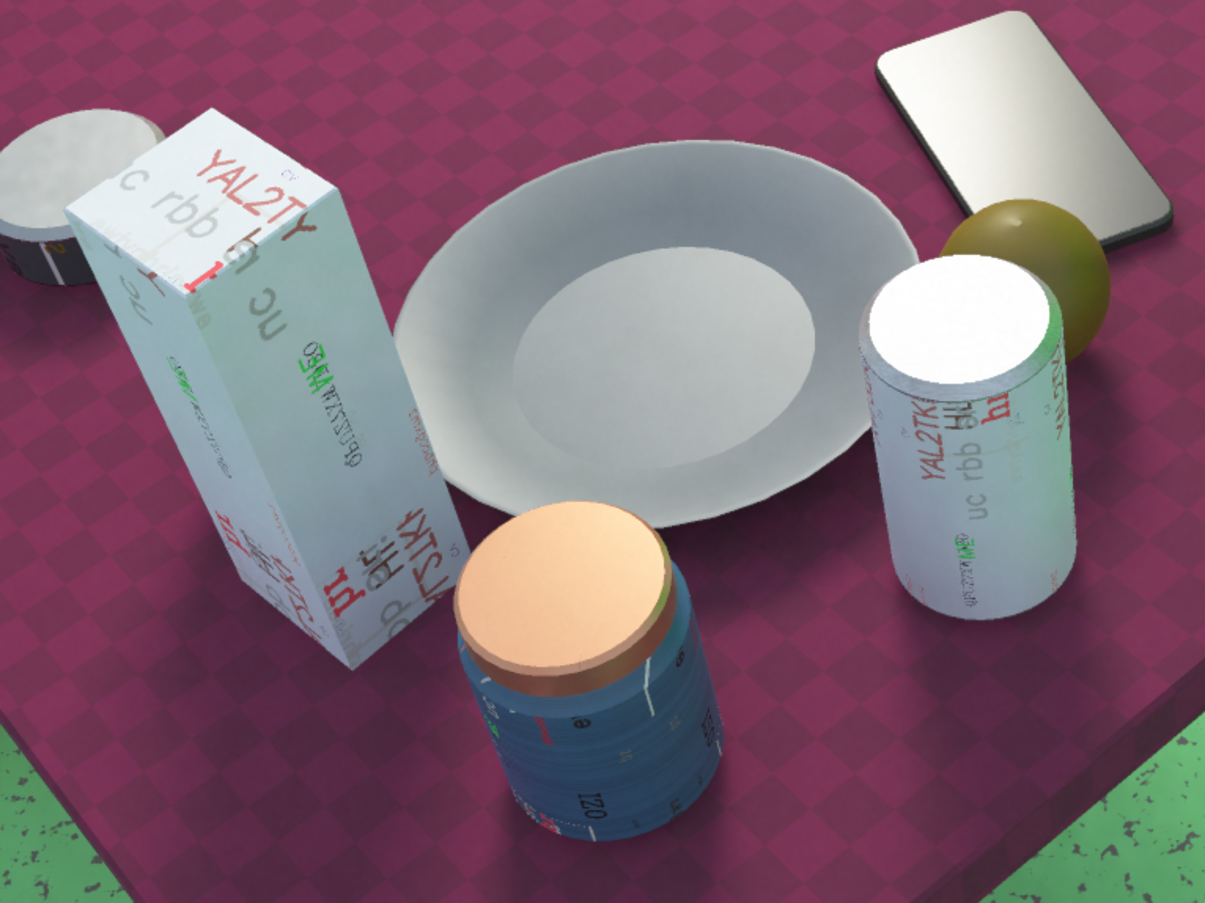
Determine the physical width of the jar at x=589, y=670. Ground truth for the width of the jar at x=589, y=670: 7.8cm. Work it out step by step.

Actual size = 7.8 cm (as stated)
So the width is 7.8 cm.
